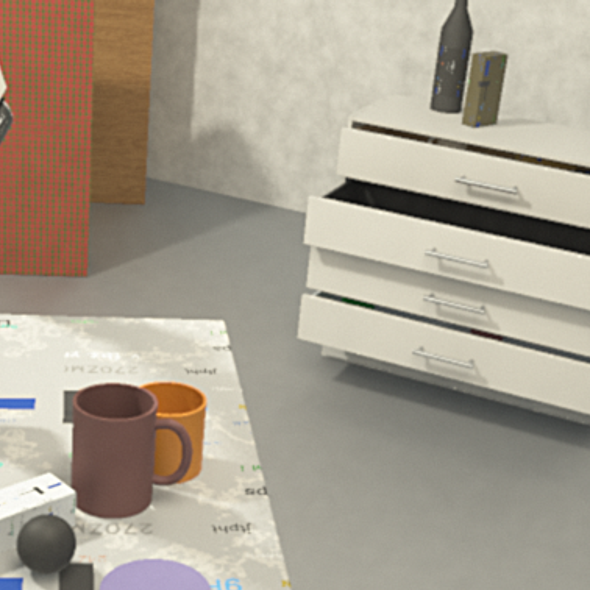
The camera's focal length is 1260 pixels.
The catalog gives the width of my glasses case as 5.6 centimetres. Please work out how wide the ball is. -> Something like 5 centimetres.
